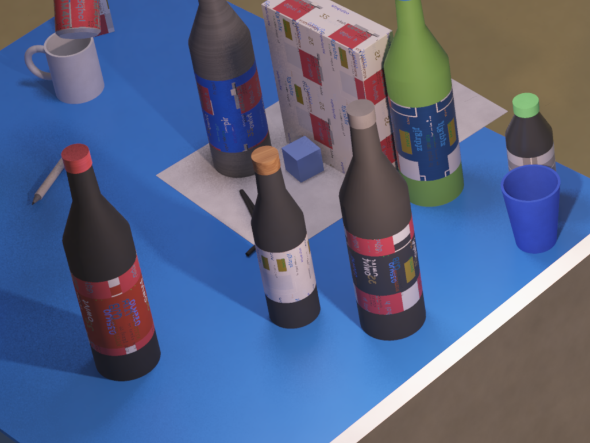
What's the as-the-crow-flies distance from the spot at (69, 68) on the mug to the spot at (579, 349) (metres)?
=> approximately 0.88 m
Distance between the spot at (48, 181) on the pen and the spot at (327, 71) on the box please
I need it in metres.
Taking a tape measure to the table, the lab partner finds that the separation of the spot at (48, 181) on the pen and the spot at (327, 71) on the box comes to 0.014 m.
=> It looks closer to 0.4 m, so I'd double-check that 0.014 m.
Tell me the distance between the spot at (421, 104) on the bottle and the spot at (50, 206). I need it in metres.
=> approximately 0.51 m
